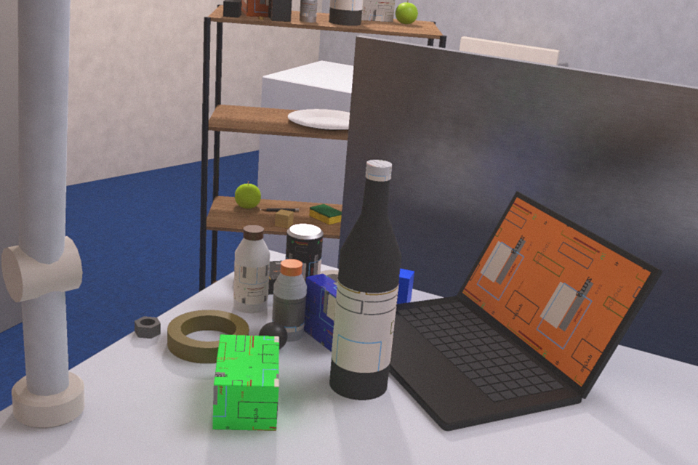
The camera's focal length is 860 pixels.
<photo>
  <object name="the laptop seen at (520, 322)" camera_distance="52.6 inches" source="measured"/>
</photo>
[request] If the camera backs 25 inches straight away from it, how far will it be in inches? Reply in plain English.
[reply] It works out to 77.6 inches.
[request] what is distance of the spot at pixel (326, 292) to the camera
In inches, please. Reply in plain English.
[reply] It's 49.9 inches away.
